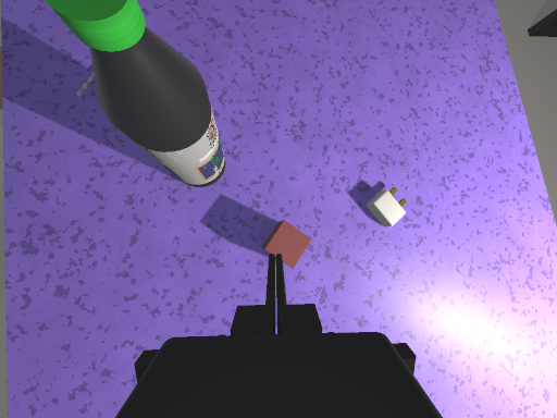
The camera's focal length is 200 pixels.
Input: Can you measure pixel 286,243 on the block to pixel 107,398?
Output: I'd say 0.26 meters.
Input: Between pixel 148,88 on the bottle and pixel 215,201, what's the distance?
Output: Around 0.169 meters, point to point.
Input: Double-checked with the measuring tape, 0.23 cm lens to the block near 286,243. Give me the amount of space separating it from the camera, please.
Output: About 0.235 meters, going by the photo. Is 0.23 cm a typo?
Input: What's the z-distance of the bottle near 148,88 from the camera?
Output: It's 0.109 meters away.
